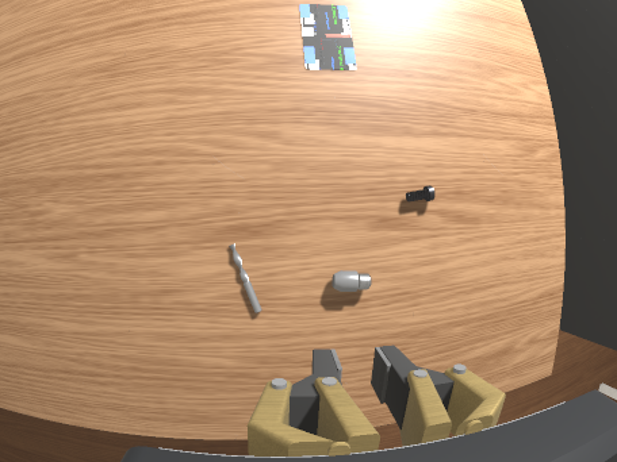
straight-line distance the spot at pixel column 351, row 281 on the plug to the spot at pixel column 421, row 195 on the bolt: 0.11 metres
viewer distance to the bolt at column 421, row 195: 0.317 metres
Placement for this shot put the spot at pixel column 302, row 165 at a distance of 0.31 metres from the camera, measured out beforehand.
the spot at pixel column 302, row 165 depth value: 0.31 metres
